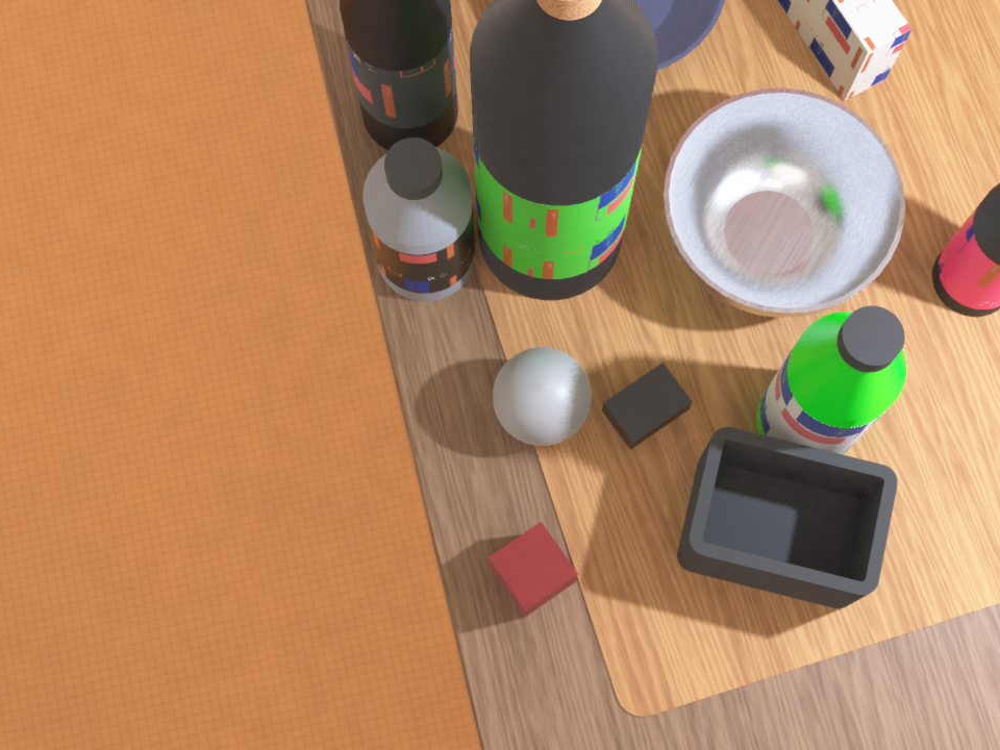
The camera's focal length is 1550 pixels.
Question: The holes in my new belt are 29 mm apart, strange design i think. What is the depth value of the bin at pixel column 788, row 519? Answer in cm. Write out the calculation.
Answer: Actual size ≈ 10.7 cm
Edges: (691, 495), (886, 543)
Size in pixels = sqrt((886 - 691)^2 + (543 - 495)^2) = 201 px
Depth = focal length * actual size / size in pixels = 1550 * 10.7 / 201 = 82.5 cm
